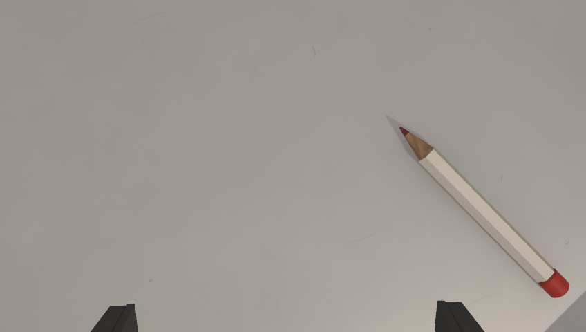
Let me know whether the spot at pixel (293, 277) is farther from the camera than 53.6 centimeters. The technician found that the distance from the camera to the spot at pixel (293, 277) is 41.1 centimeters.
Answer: Nope.
